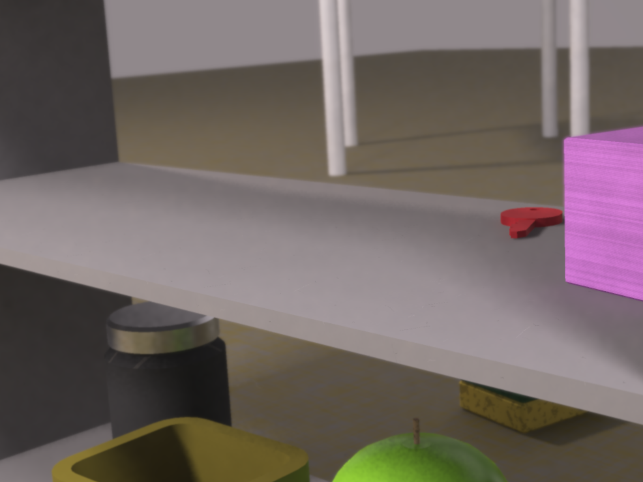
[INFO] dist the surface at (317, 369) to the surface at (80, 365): 19cm.
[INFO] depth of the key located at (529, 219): 41.2cm.
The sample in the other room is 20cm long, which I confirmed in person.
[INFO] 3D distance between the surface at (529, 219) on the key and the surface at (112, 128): 33.9cm.
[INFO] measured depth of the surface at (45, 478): 61.7cm.
